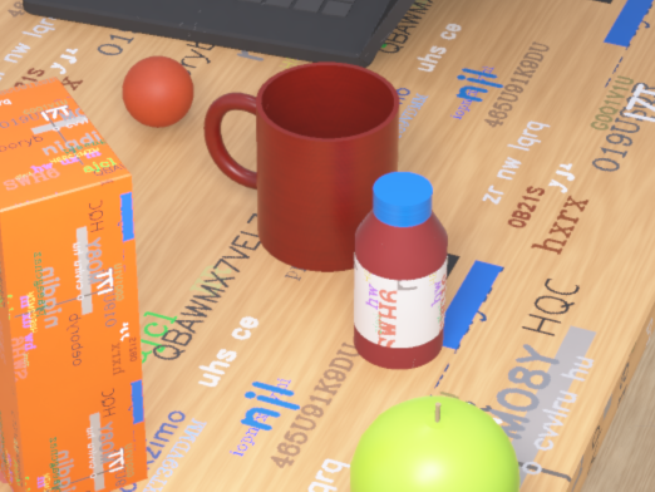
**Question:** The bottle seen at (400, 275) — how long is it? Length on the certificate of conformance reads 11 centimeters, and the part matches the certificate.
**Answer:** 11 centimeters

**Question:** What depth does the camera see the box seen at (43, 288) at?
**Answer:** 105.3 centimeters

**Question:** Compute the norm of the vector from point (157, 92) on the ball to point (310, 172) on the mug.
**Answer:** 16.6 centimeters

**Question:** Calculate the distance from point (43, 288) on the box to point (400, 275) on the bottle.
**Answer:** 21.5 centimeters

